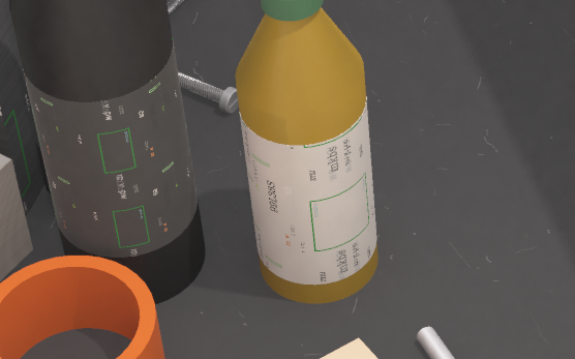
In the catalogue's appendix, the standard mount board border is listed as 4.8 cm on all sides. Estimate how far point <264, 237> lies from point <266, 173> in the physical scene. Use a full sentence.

As the crow flies, point <266, 173> to point <264, 237> is 5.3 cm.

